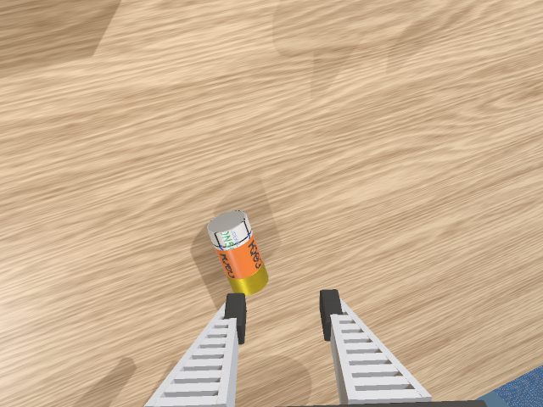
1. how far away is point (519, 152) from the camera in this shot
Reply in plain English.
The camera depth at point (519, 152) is 307 millimeters.
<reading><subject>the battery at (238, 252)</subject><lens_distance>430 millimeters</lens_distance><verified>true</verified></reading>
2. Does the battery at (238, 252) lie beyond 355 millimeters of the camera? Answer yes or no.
Yes.
